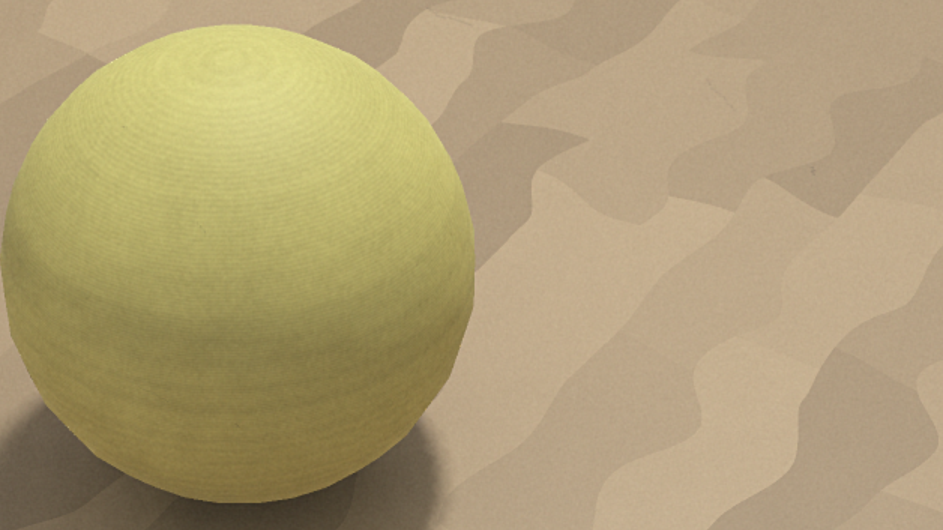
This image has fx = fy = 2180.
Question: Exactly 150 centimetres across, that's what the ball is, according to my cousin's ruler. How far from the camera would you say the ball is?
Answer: ~23.4 centimetres

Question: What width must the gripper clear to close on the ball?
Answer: Roughly 5.4 centimetres. The 150 centimetres figure must have the wrong number or unit.

